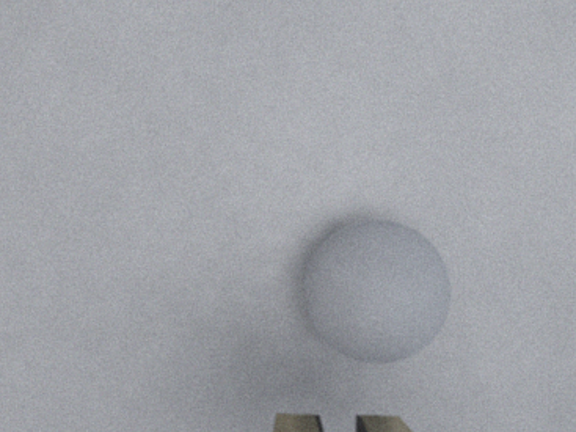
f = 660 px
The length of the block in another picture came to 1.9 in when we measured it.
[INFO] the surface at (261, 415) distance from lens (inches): 9
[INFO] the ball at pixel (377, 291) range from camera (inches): 7
